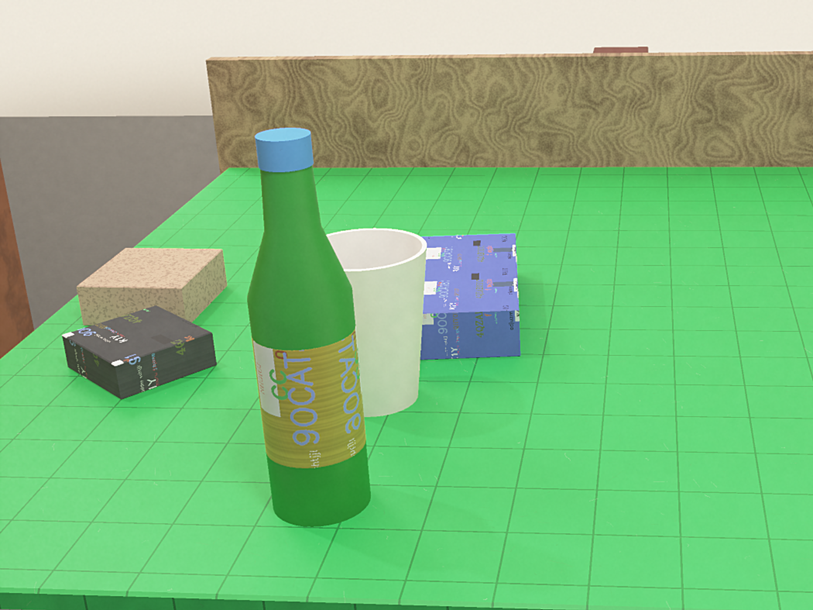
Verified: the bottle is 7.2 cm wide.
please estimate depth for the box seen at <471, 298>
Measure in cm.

117.1 cm

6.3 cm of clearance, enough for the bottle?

no

